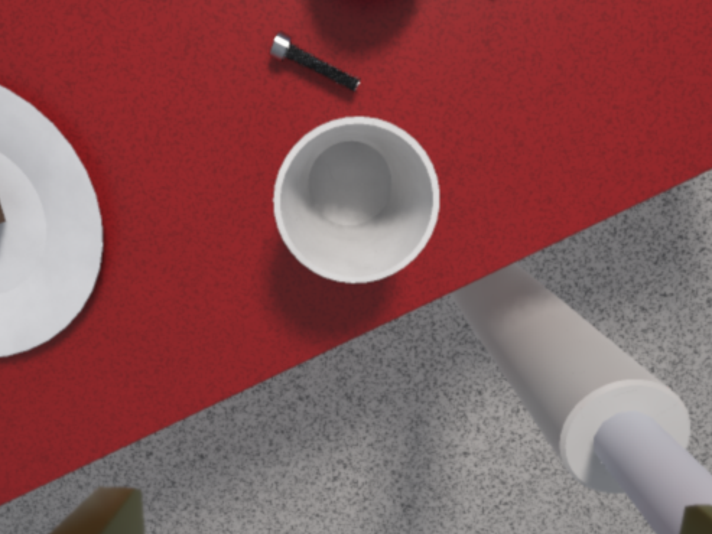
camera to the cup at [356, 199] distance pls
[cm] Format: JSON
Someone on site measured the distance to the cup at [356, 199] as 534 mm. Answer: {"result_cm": 53.4}
